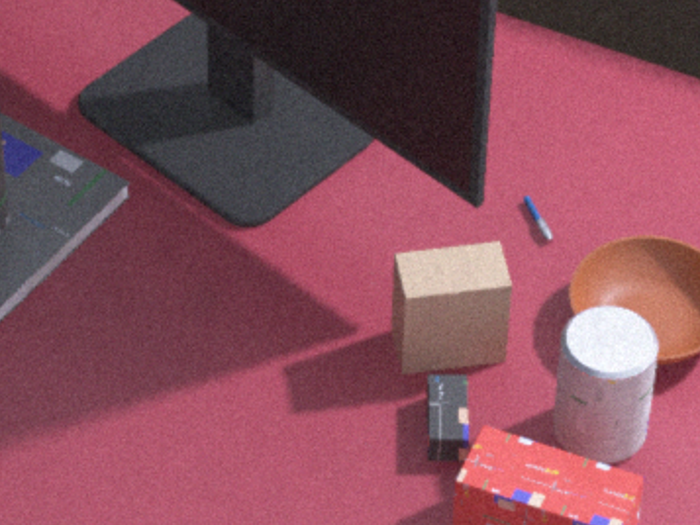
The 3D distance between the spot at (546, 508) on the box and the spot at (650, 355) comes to 15 centimeters.
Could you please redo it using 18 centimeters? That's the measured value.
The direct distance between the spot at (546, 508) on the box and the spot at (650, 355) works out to 18 centimeters.
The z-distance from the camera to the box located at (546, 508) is 300 centimeters.
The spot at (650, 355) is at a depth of 306 centimeters.
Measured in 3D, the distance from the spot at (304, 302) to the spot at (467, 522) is 33 centimeters.
